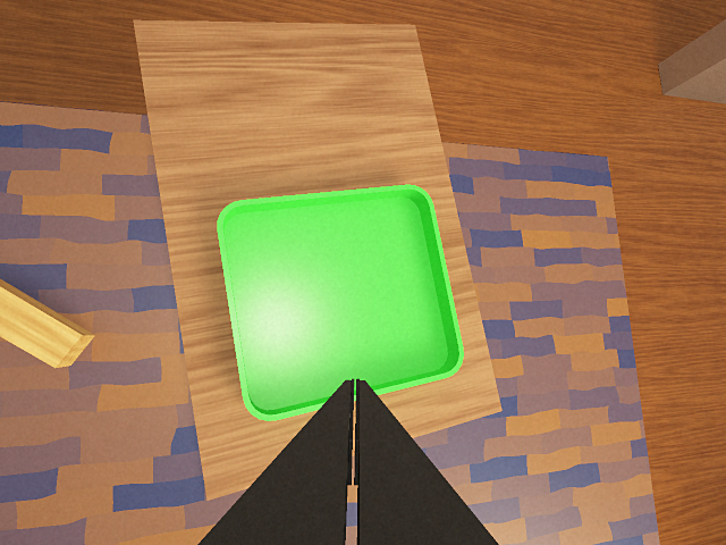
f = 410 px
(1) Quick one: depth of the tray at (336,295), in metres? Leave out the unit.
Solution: 0.377
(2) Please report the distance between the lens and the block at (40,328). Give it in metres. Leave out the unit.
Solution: 0.293
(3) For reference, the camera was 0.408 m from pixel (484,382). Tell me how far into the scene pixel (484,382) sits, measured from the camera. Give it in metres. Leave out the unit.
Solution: 0.408
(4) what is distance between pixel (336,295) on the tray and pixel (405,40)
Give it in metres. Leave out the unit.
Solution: 0.286
